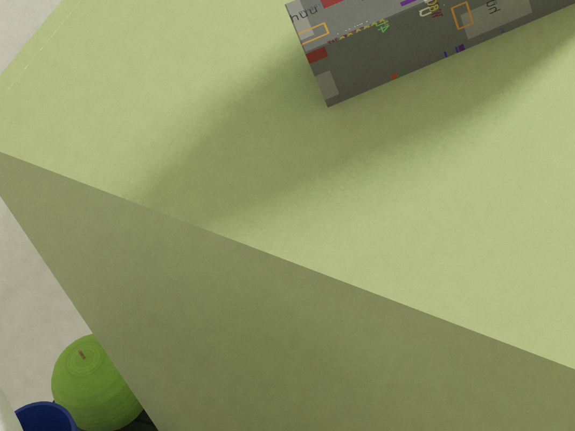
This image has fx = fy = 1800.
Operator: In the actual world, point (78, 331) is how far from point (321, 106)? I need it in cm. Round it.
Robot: 178 cm
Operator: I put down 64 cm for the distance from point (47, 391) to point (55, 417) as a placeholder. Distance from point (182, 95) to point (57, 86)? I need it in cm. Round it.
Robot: 8 cm
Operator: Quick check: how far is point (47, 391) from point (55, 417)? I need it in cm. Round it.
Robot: 133 cm
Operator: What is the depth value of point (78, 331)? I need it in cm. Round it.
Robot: 272 cm
